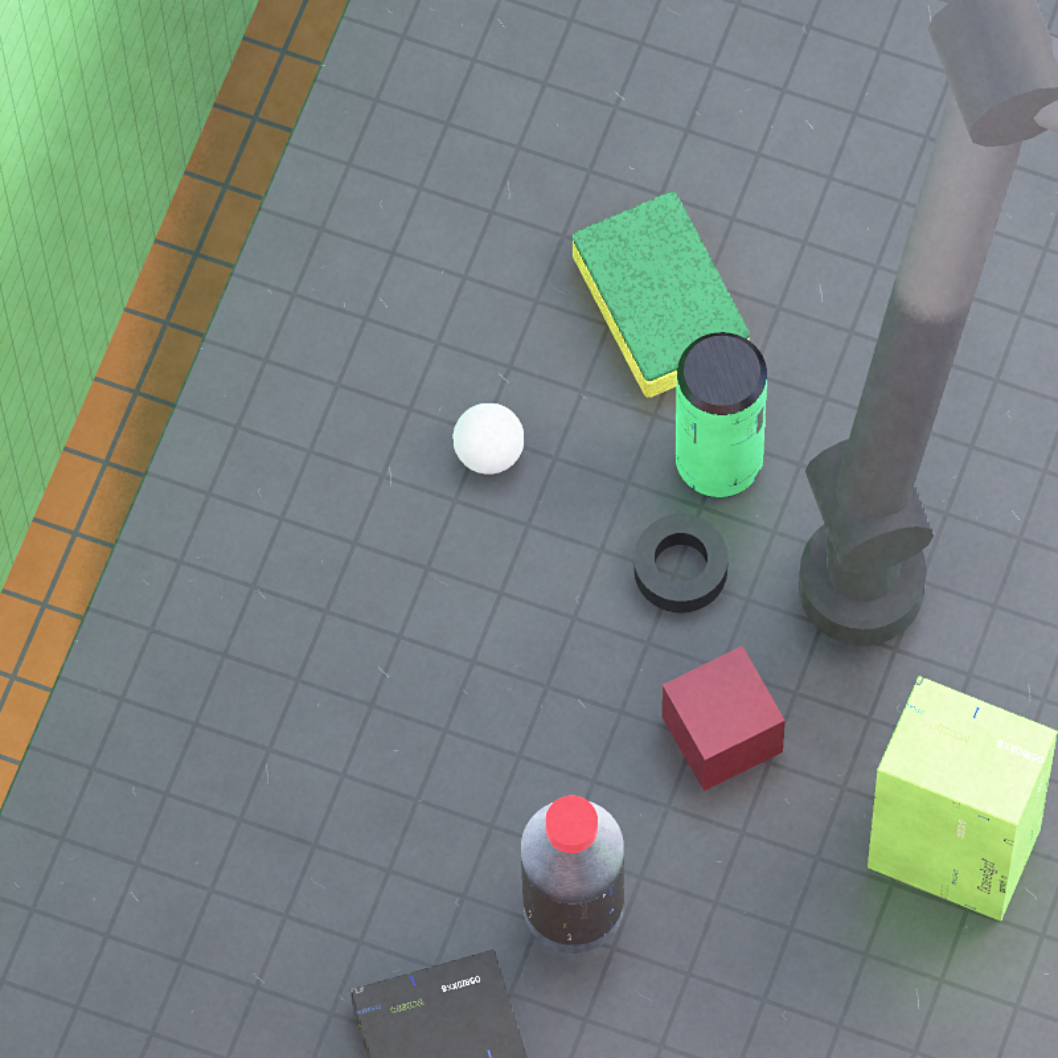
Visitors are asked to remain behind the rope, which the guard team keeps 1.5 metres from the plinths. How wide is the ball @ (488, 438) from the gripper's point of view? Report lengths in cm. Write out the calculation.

Distance from the camera ≈ 383.2 cm
Edge pixels: (454, 438), (523, 438)
Size in the image = 523 − 454 = 69 px
Focal length ≈ 6380 px
Actual size = distance from the camera × size in the image ÷ focal length = 383.2 × 69 ÷ 6380 = 4.1 cm
